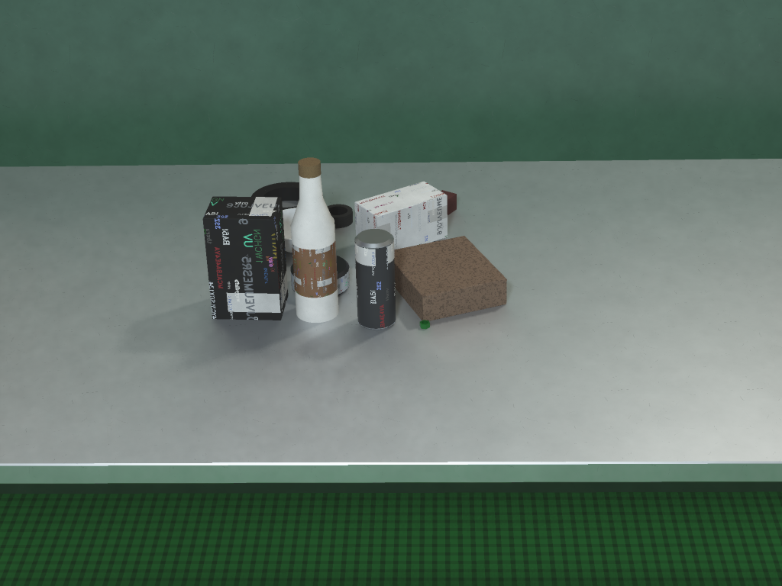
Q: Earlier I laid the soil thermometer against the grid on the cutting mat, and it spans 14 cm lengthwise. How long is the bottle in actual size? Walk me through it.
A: Depth ≈ 198.2 cm
Endpoints: (309, 158), (317, 322)
Size in the image = √((317 - 309)² + (322 - 158)²) = 164 px
Focal length ≈ 1460 px
Real size = depth × size in the image / focal length = 198.2 × 164 / 1460 = 22.3 cm
